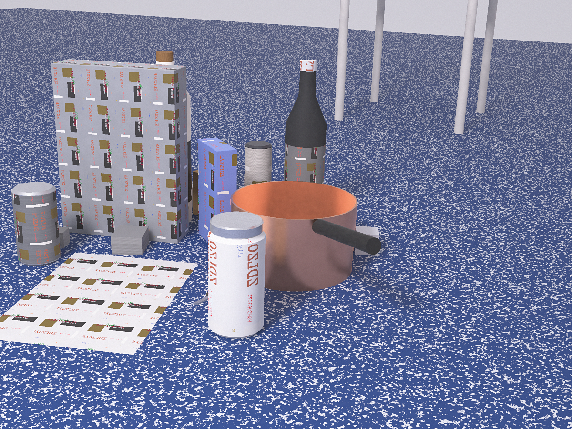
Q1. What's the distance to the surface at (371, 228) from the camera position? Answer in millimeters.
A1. 1254 mm

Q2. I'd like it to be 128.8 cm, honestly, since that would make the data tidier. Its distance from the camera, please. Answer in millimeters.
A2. 1254 mm

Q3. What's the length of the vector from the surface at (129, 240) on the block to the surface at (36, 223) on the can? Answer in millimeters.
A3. 151 mm

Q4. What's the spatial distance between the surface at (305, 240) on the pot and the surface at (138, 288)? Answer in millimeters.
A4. 259 mm

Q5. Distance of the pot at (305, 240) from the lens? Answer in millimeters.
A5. 1065 mm

